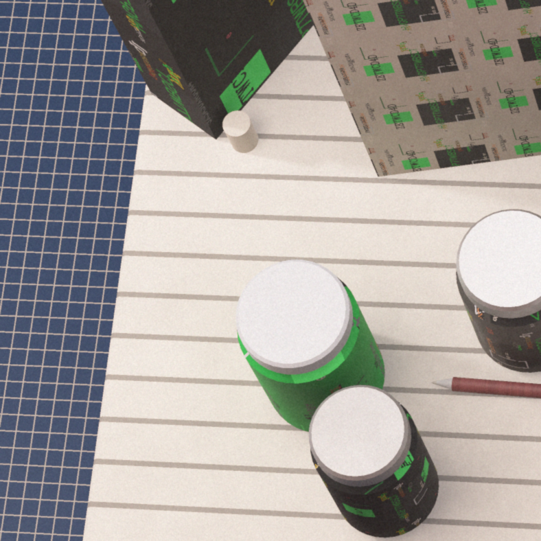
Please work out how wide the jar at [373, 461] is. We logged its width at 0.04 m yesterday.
0.04 m
